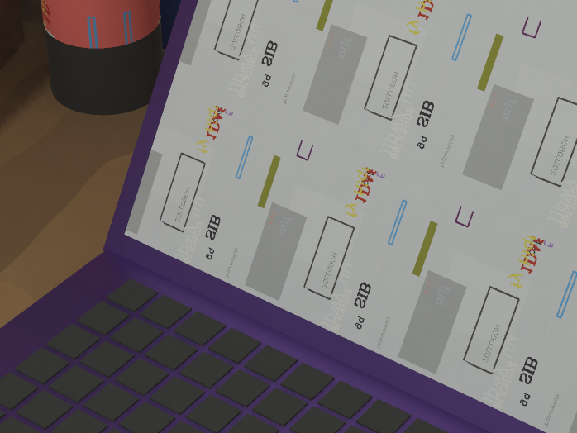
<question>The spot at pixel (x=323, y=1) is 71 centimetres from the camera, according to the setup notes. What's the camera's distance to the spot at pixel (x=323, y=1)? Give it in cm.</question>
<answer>71 centimetres.</answer>
